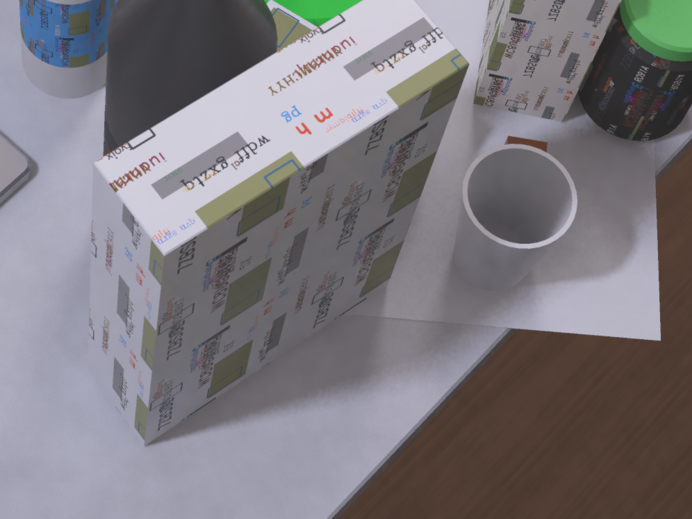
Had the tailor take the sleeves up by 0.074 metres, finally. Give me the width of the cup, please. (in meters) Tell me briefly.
The cup: about 0.066 metres.
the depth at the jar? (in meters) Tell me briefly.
Around 1.184 metres.
